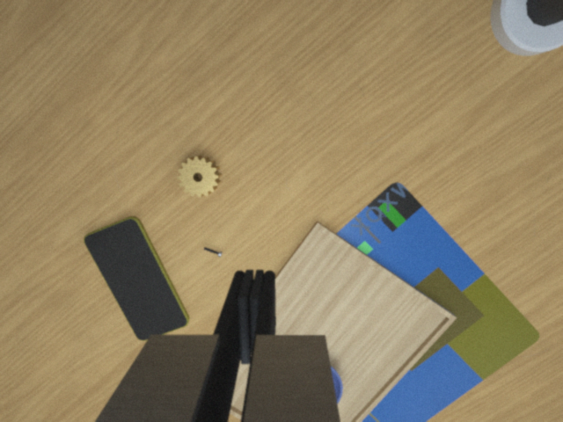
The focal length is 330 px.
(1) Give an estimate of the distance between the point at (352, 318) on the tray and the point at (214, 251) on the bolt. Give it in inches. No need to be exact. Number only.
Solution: 8
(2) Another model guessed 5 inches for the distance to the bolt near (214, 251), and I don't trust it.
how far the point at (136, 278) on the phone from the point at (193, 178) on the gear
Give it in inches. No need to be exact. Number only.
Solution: 6
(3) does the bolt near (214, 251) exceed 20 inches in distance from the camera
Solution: no
